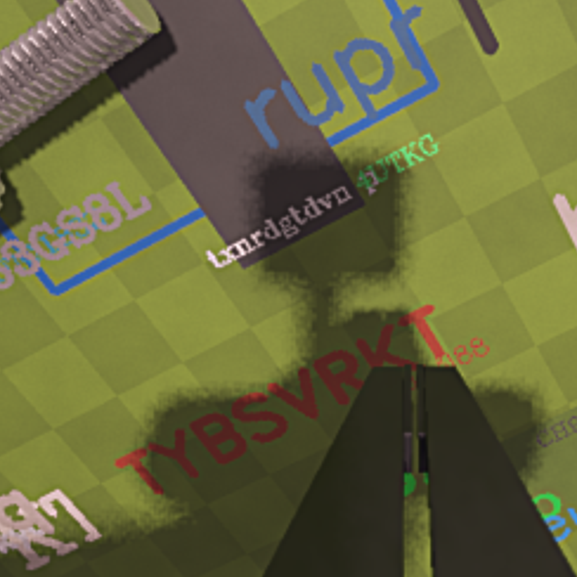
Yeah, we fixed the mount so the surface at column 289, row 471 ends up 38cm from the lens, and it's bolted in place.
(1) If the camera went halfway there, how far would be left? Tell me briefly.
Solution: That would be 19cm.
